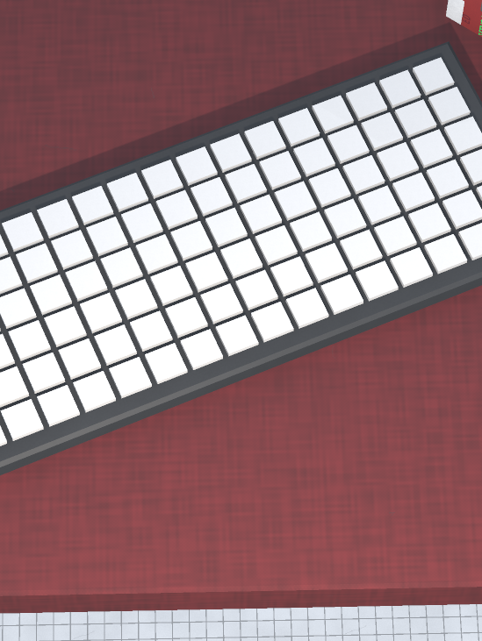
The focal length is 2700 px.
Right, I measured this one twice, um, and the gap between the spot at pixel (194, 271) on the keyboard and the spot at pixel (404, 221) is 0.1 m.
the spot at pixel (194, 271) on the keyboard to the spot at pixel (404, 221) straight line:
0.1 m
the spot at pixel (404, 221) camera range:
1.25 m
